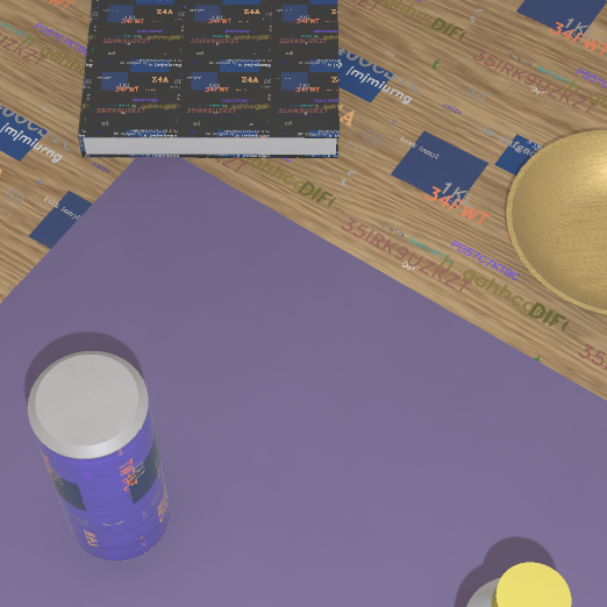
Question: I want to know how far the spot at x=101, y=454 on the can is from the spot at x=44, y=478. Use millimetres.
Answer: 147 mm

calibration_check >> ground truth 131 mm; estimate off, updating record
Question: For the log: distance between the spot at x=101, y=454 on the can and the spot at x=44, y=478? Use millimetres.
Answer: 131 mm

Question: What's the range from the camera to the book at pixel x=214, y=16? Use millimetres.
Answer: 741 mm

